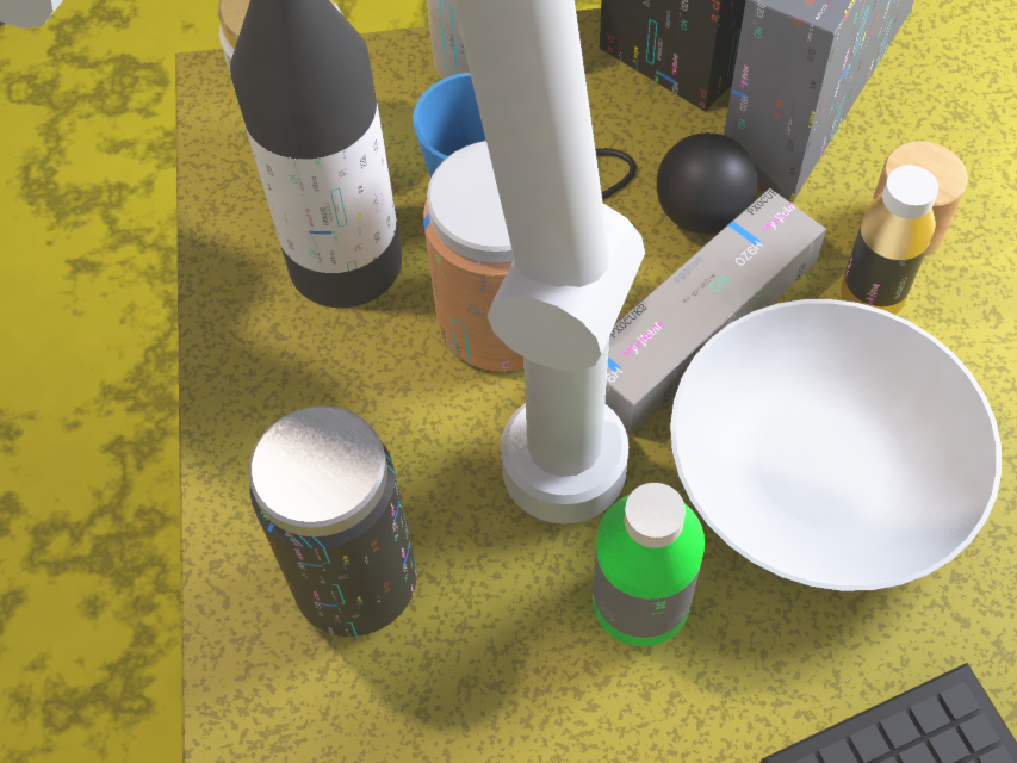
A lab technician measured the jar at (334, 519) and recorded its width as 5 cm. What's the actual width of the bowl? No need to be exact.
Approx. 14 cm
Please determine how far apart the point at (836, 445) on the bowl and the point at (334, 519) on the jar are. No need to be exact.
Approx. 25 cm
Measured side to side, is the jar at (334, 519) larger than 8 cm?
Nope
